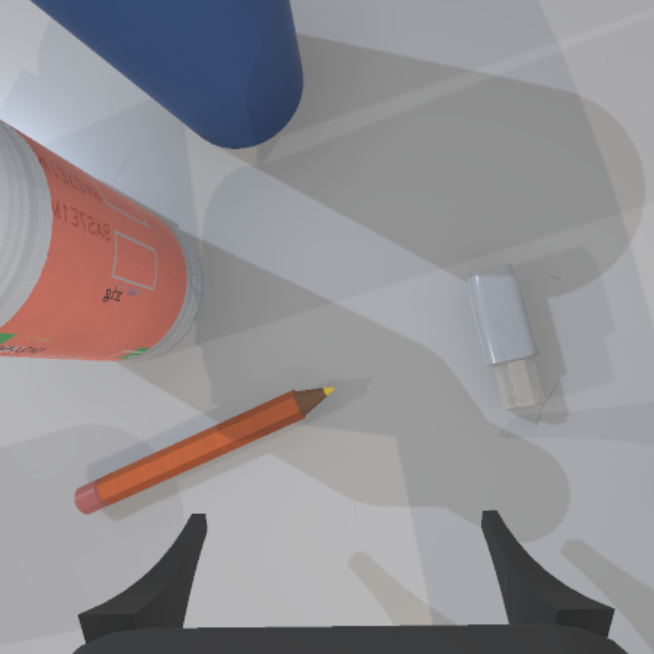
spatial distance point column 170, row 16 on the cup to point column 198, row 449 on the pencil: 12 centimetres
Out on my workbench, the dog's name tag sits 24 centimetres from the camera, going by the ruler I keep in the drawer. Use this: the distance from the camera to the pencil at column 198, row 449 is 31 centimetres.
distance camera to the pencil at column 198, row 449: 31 centimetres
